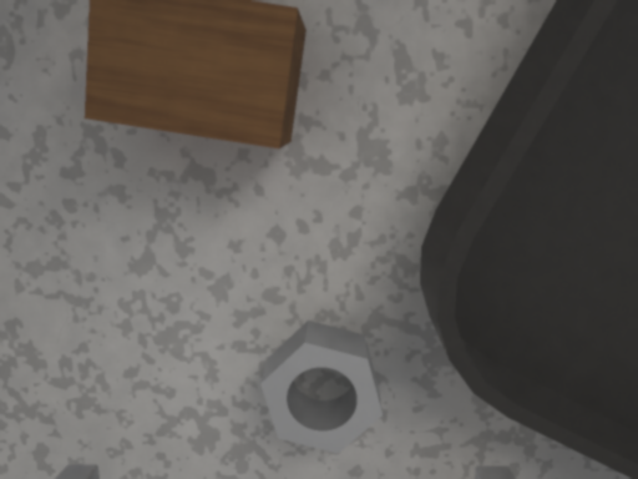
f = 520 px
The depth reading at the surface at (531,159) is 17.8 centimetres.
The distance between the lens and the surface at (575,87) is 17.2 centimetres.
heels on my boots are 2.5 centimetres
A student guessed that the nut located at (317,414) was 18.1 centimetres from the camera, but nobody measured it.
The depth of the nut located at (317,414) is 19.5 centimetres.
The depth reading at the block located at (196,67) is 14.1 centimetres.
